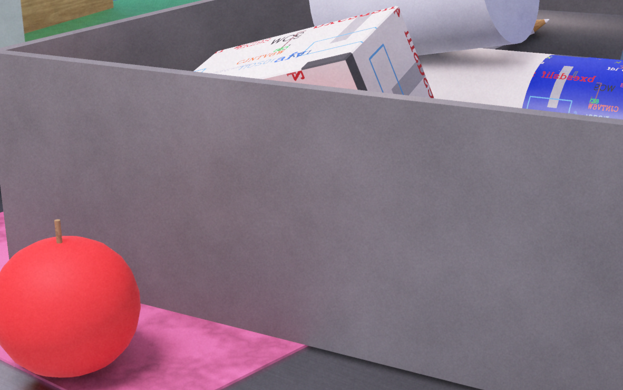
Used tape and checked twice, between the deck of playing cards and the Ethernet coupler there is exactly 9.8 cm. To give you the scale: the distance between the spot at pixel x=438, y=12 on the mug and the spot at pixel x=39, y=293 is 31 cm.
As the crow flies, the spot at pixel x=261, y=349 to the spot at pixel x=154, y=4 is 614.7 cm.
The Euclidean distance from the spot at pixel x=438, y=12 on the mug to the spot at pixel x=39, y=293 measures 31 cm.
